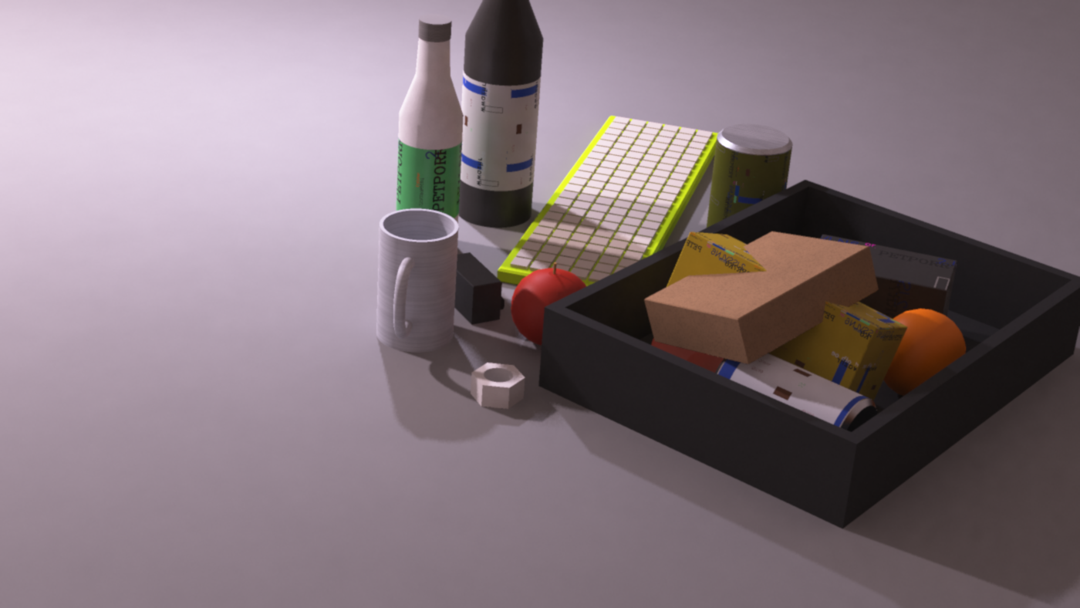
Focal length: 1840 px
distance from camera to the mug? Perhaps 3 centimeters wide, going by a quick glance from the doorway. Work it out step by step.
Actual size ≈ 6.6 cm
Endpoints: (378, 278), (455, 282)
Size in the image = sqrt((455 - 378)^2 + (282 - 278)^2) = 77 px
Distance from the camera = focal length * actual size / size in the image = 1840 * 6.6 / 77 = 157.7 cm
